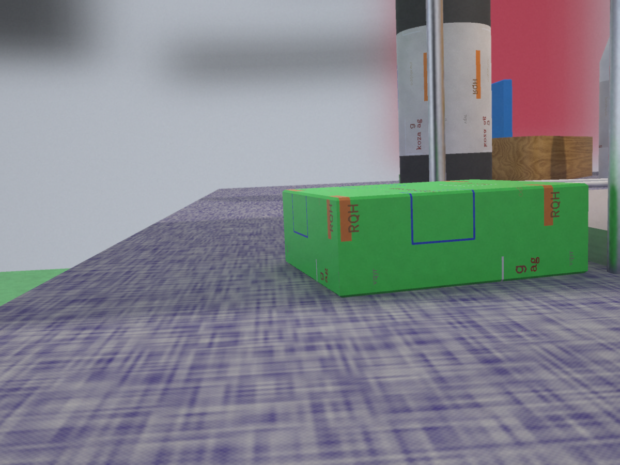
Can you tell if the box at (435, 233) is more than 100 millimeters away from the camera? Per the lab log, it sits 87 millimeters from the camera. No
